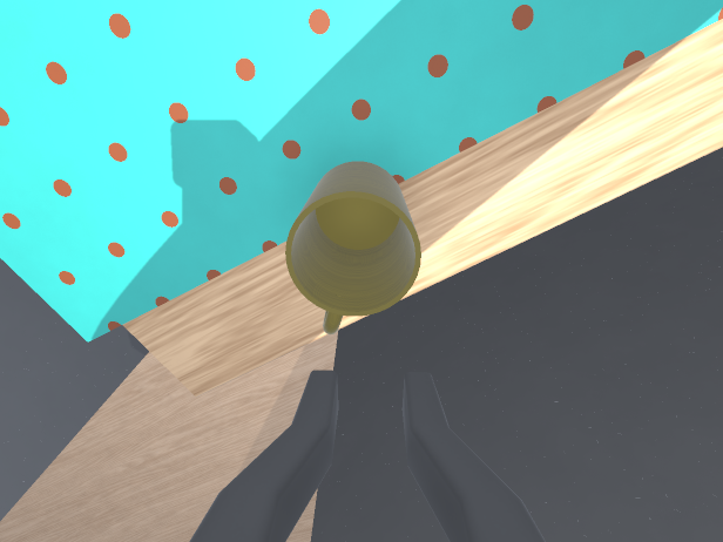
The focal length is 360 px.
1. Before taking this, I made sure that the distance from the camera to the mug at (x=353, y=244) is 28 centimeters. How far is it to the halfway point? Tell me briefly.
That comes to 14 centimeters.
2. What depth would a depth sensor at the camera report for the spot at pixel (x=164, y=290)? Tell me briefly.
In camera coordinates, the spot at pixel (x=164, y=290) has a depth of 30.5 centimeters.
